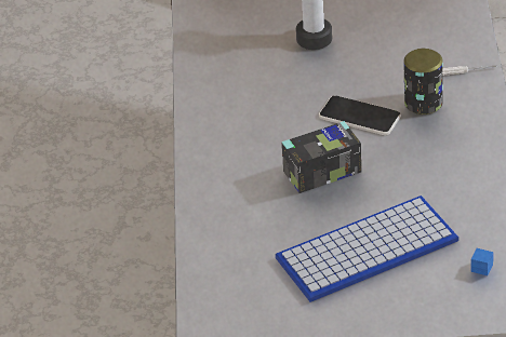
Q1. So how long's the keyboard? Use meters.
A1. 0.3 metres.

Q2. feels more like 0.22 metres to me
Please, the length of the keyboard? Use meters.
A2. 0.3 metres.

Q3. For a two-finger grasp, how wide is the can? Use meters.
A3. 0.07 metres.

